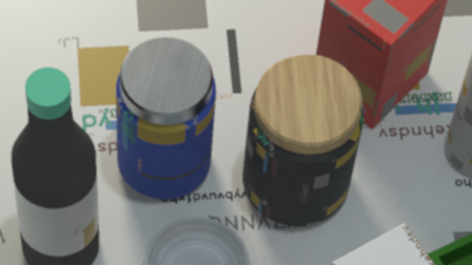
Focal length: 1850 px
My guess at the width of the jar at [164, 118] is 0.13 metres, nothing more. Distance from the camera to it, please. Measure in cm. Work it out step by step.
Real size ≈ 7.2 cm
Opposite edges: (116, 118), (214, 118)
Size in the image = 214 - 116 = 98 px
Depth = focal length × real size / size in the image = 1850 × 7.2 / 98 = 135.9 cm
